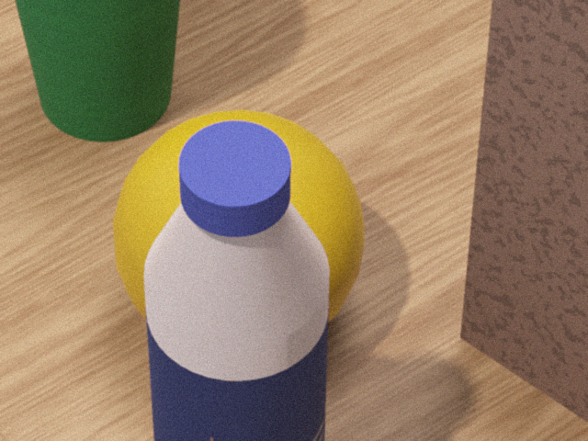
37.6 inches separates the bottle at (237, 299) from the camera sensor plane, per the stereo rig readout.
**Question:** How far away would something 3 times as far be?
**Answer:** 112.8 inches.

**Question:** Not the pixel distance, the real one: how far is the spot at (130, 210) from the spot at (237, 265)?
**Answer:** Around 6.1 inches.

